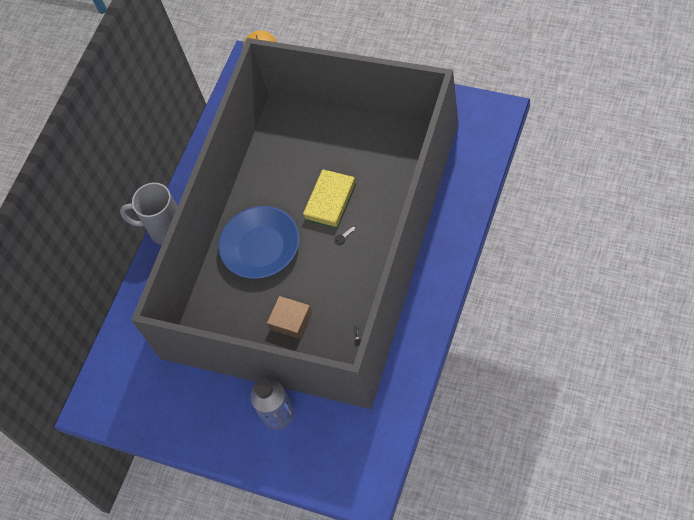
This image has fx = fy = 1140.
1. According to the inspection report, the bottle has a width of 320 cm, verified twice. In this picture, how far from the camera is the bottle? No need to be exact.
It's 187 cm away.
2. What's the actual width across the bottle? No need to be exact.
320 cm can't be right. It looks like about 6 cm.
